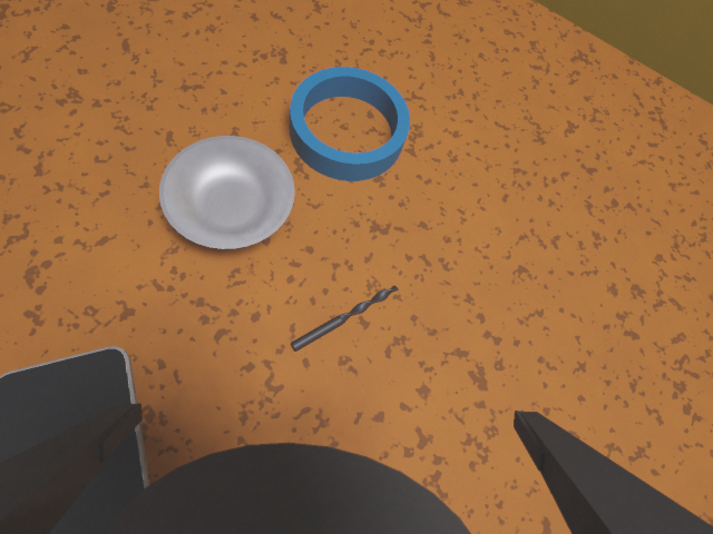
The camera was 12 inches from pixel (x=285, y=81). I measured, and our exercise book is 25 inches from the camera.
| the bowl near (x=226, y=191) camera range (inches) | 10.4 |
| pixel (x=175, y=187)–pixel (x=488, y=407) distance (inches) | 7.7 |
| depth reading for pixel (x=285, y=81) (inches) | 12 |
